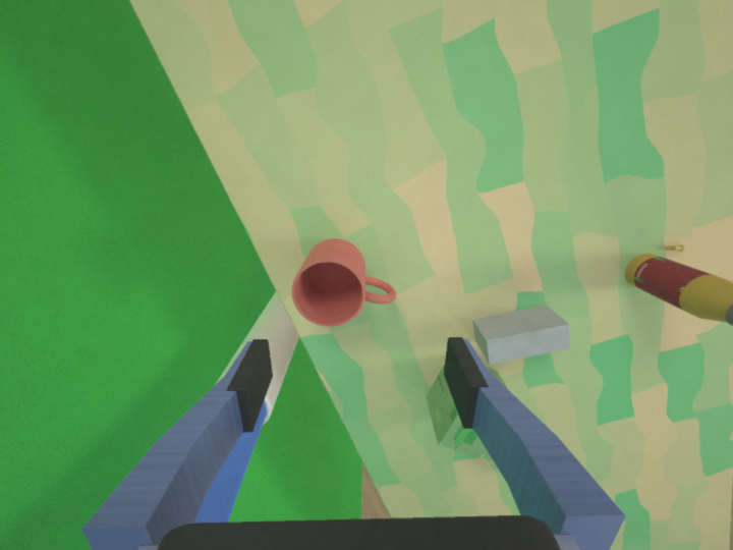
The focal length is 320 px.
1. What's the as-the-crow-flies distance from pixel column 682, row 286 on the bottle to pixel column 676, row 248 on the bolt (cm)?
8.5
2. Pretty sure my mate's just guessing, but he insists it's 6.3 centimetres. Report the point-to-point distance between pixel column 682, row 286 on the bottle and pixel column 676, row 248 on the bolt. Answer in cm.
8.5
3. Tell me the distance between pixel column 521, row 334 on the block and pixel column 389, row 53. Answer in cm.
33.6
